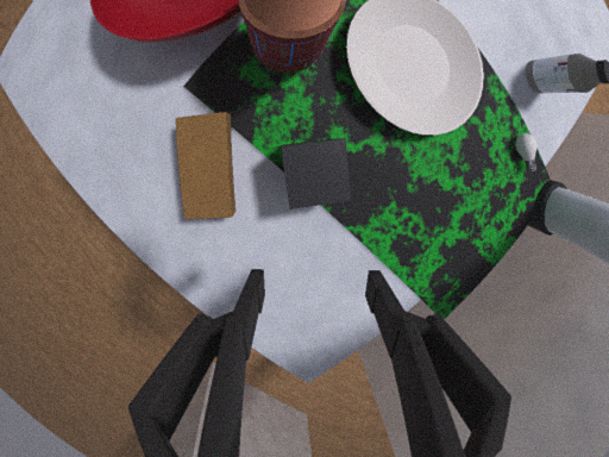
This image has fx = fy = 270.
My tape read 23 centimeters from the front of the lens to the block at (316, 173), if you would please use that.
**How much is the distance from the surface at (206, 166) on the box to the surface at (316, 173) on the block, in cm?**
10.7

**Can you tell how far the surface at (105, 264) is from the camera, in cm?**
107.1

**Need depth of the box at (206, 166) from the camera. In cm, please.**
24.7

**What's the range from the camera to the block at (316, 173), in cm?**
23

